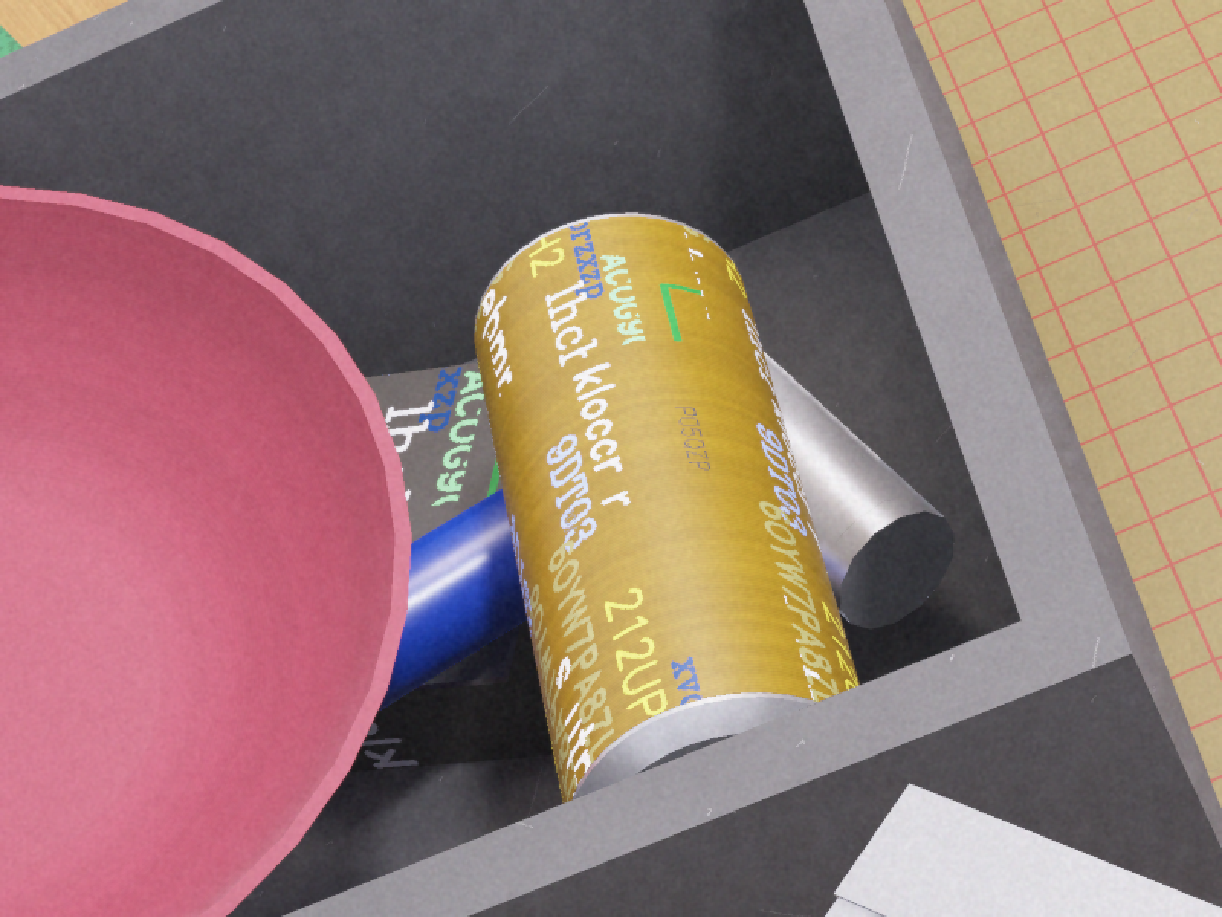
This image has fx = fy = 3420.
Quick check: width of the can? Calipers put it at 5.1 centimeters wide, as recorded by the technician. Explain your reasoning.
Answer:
True size: about 5.1 cm (given)
No estimate is needed, so the answer is 5.1 cm.
